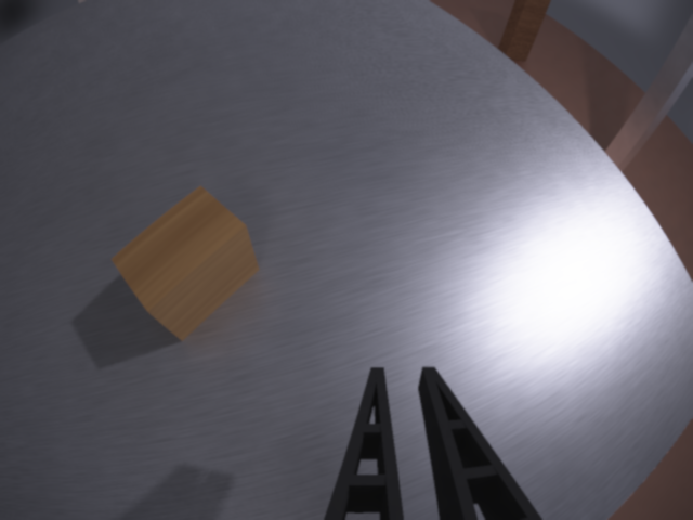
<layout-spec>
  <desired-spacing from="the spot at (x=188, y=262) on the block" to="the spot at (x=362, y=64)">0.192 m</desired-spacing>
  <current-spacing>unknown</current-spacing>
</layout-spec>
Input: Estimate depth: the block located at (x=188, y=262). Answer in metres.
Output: 0.125
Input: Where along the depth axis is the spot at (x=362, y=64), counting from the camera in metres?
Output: 0.28
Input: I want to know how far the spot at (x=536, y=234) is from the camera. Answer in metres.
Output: 0.195
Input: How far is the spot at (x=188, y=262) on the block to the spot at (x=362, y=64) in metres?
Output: 0.252
